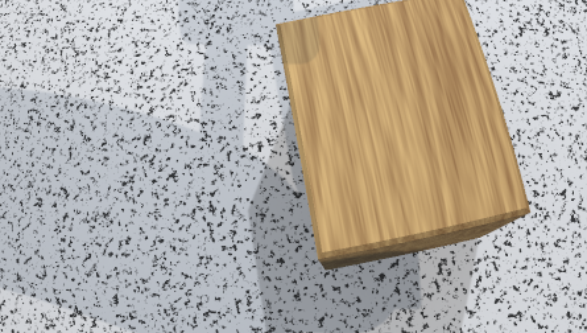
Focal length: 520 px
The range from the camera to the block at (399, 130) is 4.6 inches.
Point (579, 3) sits 6.9 inches from the camera.
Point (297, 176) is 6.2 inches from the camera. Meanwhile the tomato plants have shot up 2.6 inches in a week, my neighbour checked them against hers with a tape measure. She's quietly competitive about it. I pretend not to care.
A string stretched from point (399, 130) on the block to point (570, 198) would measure 3 inches.
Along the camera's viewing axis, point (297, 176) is 6.2 inches out.
